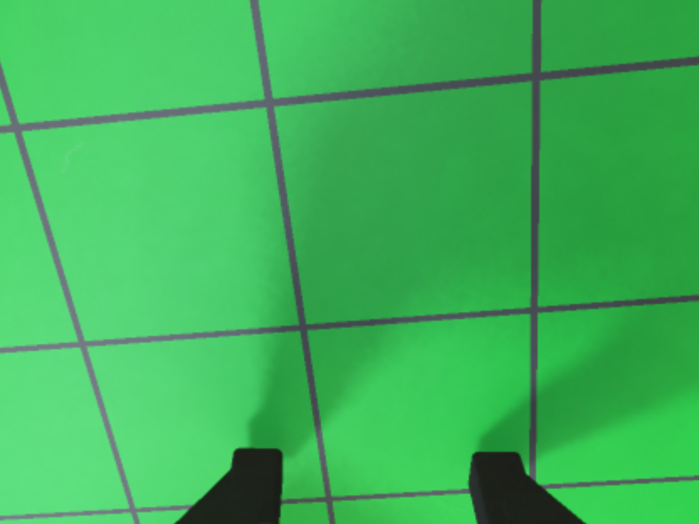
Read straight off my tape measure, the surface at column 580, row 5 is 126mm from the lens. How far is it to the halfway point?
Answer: 63mm
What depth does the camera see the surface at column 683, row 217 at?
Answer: 141mm
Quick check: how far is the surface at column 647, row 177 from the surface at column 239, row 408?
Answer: 90mm
